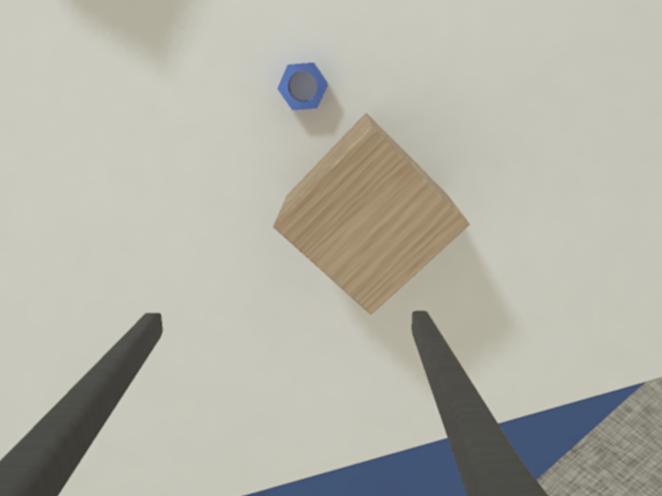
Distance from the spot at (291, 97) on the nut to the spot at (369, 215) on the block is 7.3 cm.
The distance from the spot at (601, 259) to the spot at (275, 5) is 20.8 cm.
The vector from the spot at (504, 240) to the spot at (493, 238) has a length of 0.6 cm.
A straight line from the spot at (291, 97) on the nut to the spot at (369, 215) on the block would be 7.3 cm long.
